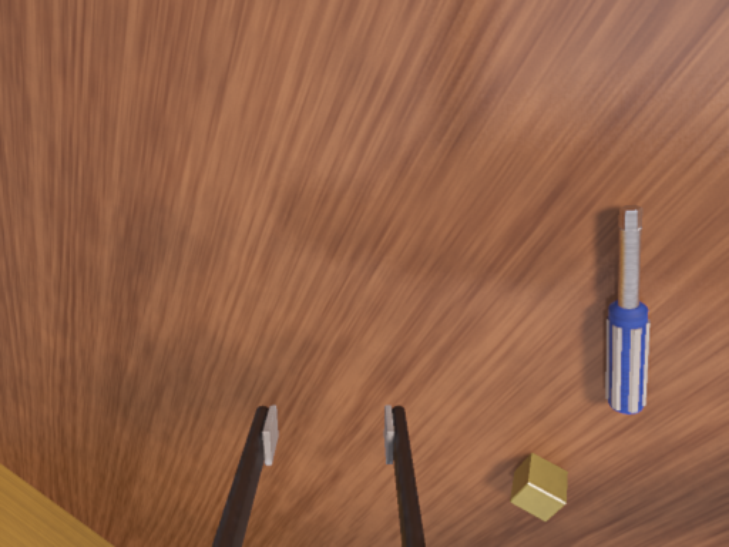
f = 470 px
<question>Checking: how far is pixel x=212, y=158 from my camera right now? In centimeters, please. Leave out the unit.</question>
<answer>32.3</answer>
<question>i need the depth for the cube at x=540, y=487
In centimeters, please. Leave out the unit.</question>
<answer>31.9</answer>
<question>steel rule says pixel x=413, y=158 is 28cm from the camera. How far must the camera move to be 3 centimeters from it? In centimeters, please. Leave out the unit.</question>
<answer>25</answer>
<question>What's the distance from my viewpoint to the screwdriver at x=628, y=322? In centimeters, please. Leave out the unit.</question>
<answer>25.7</answer>
